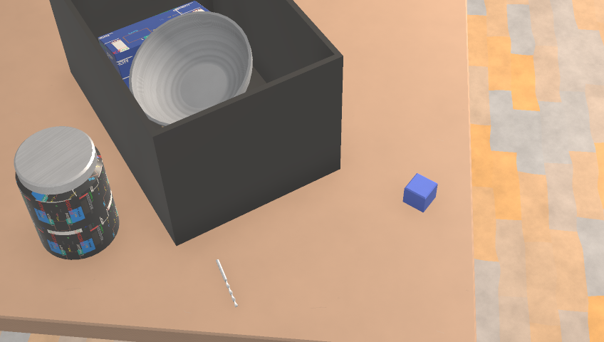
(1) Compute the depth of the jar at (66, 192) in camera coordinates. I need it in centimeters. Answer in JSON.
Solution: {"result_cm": 83.7}
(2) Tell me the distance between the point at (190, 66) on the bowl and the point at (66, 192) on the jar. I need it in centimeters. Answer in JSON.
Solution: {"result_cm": 22.5}
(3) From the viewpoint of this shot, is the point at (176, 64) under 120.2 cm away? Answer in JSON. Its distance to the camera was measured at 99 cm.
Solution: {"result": true}
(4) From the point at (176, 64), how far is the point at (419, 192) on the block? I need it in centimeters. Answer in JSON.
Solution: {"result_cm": 30.2}
